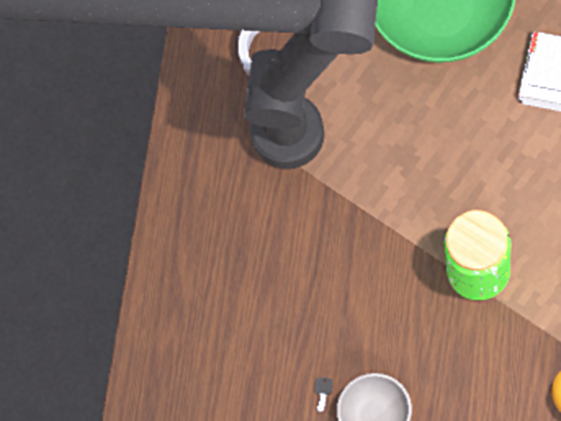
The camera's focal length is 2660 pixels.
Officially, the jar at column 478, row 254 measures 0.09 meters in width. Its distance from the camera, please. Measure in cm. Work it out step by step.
Physical size ≈ 9.0 cm (as stated)
Edge pixels: (445, 254), (509, 254)
Apparent size = 509 − 445 = 64 px
Distance from the camera = focal length × physical size / apparent size = 2660 × 9.0 / 64 = 374.1 cm
